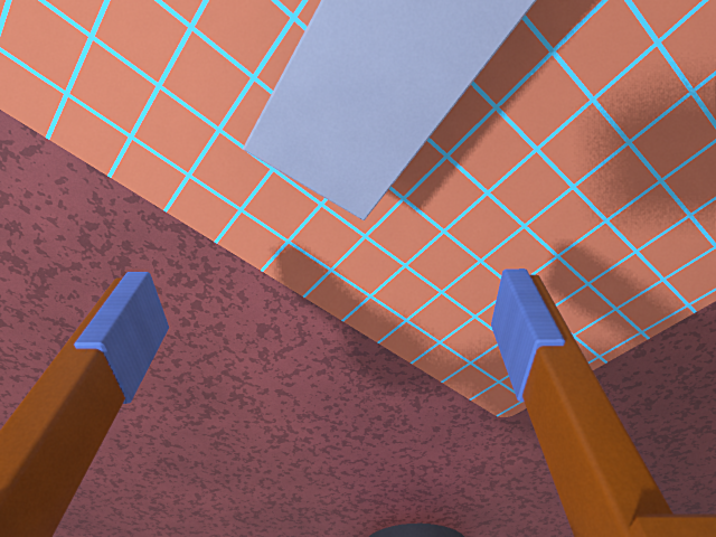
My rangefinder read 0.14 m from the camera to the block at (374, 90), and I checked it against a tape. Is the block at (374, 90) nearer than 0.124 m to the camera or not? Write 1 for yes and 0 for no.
0
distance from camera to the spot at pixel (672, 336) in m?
0.269
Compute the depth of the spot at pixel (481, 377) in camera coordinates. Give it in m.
0.29
